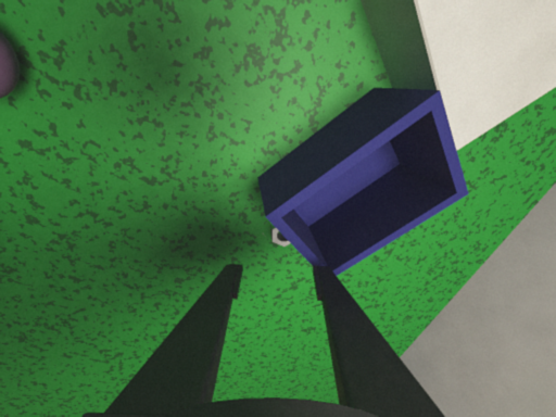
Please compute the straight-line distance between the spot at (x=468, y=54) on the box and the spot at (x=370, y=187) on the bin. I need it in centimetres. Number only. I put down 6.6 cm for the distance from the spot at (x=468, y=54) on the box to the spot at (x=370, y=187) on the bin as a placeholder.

8.7

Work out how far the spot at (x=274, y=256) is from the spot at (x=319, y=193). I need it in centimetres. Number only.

6.8

